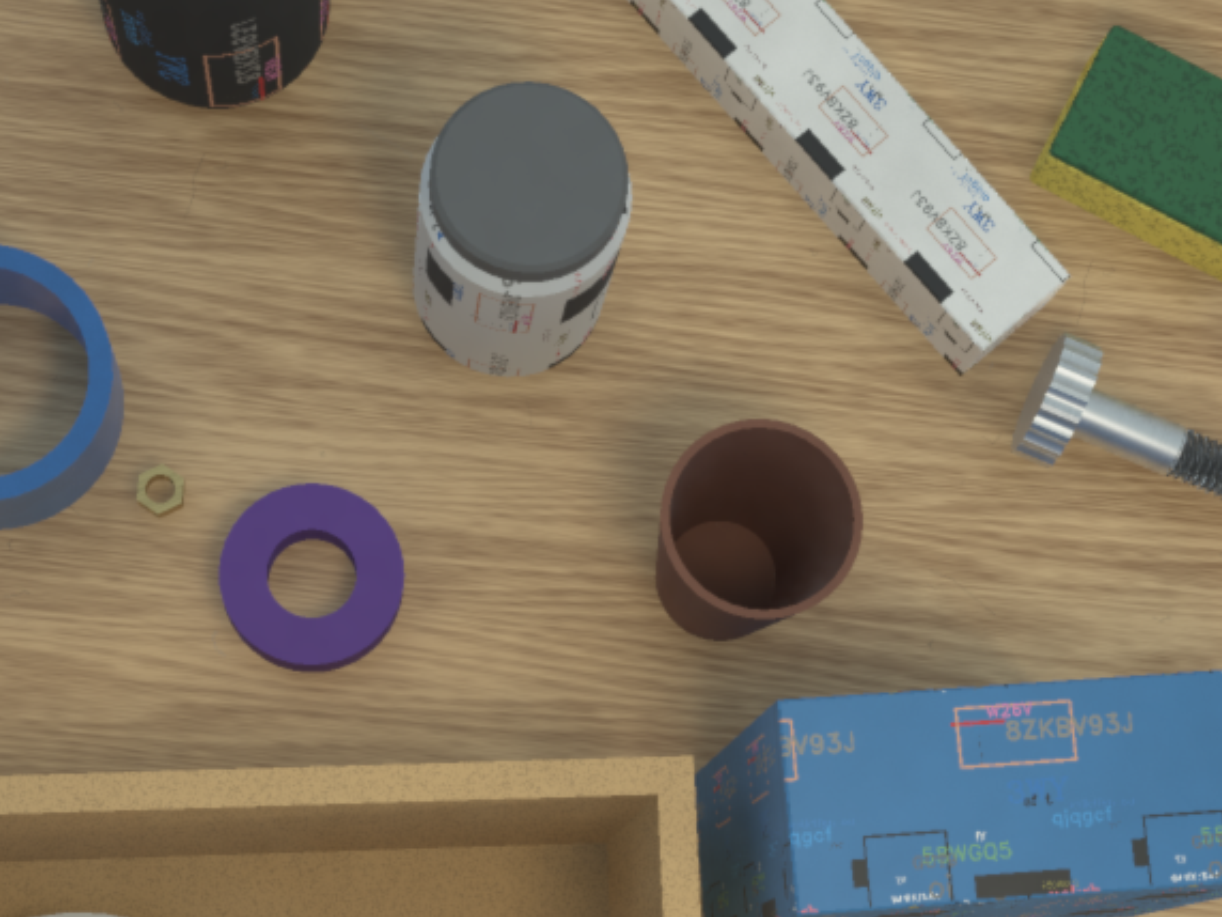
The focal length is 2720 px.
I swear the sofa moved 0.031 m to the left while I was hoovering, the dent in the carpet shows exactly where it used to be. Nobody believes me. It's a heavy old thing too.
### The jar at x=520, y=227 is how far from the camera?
Roughly 0.881 m from the viewpoint.

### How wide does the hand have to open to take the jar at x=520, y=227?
Probably around 0.068 m.

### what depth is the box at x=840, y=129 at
Roughly 0.994 m.

